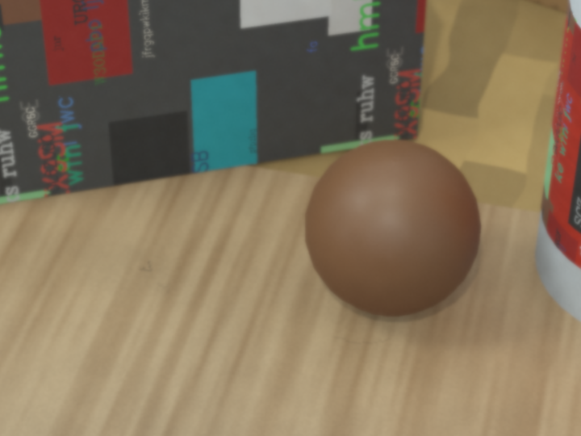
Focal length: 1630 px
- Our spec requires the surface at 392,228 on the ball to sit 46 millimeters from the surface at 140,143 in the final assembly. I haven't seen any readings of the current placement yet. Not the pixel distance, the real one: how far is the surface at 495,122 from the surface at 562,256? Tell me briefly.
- Around 72 millimeters, point to point.
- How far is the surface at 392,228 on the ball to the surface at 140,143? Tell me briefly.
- ~82 millimeters
